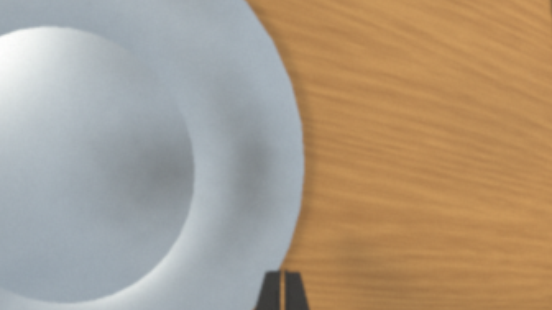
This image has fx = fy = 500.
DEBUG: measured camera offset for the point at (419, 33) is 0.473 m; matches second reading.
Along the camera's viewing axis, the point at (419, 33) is 0.473 m out.
